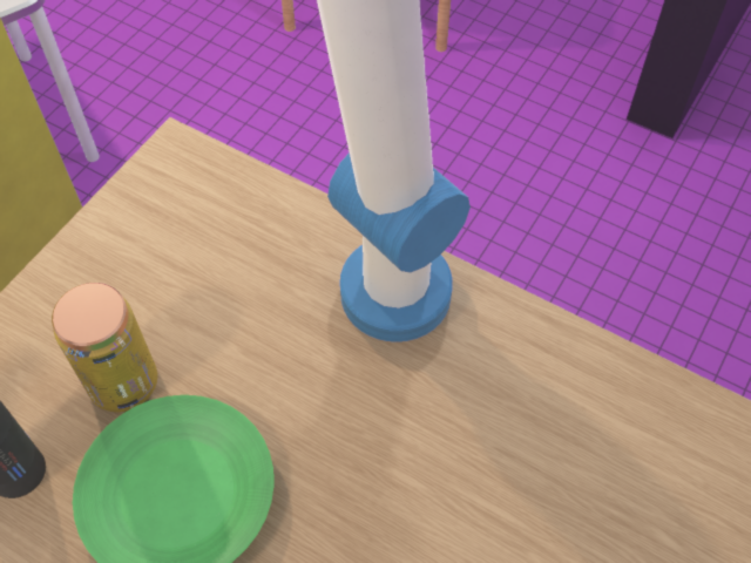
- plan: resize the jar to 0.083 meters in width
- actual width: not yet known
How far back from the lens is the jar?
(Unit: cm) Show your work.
True size ≈ 7.5 cm
Edges: (70, 364), (139, 329)
Size in pixels = √((139 - 70)² + (364 - 329)²) = 77 px
Focal length ≈ 950 px
Depth = focal length × true size / size in pixels = 950 × 7.5 / 77 = 92.5 cm
